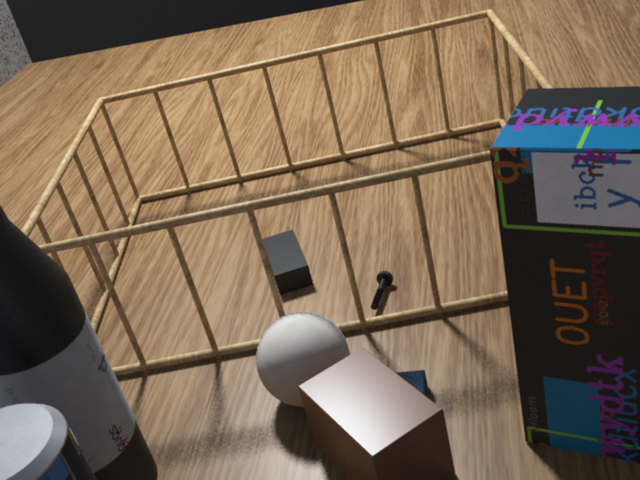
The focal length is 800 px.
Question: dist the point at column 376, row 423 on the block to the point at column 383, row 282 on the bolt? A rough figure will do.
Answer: approx. 18 centimetres

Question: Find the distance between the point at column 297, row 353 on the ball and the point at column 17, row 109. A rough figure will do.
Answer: approx. 85 centimetres

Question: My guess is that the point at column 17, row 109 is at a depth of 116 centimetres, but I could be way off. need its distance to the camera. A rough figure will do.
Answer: approx. 115 centimetres

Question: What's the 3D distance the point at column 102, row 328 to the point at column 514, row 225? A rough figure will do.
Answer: approx. 37 centimetres

